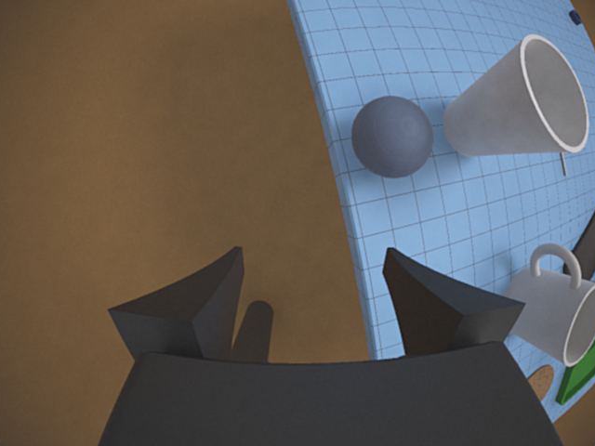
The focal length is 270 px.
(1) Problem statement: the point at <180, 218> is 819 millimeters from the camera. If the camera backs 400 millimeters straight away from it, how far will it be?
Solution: 1219 millimeters
